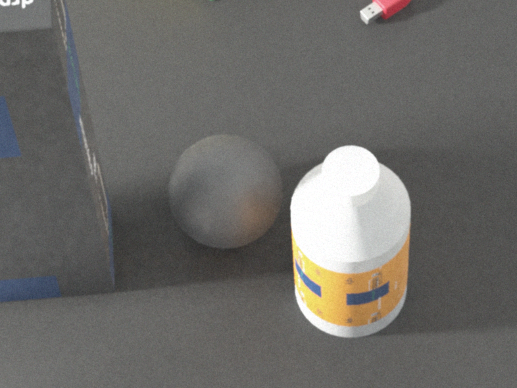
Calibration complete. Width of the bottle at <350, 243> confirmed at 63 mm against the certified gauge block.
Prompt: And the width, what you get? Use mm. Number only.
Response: 63

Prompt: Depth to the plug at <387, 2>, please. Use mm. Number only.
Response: 1289

